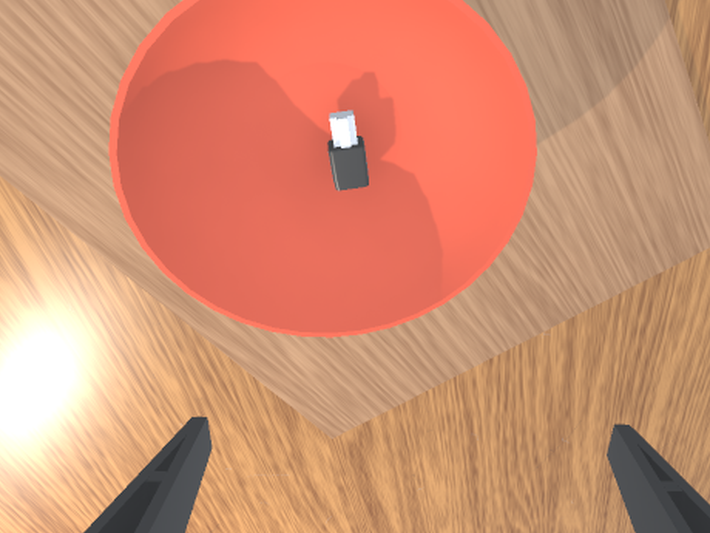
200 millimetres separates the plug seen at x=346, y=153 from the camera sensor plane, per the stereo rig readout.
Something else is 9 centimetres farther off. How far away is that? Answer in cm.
29 centimetres
